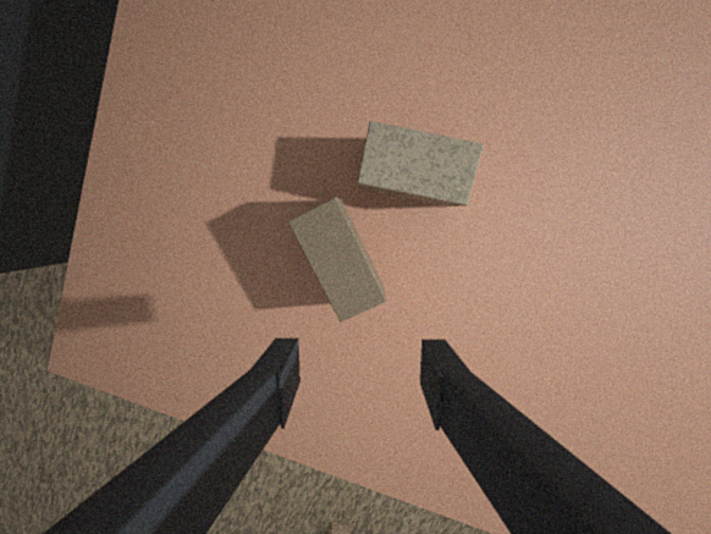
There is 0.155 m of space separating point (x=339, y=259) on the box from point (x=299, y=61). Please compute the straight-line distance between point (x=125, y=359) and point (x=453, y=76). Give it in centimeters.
37.3 centimeters.
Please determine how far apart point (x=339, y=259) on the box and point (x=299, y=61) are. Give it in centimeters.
15.5 centimeters.
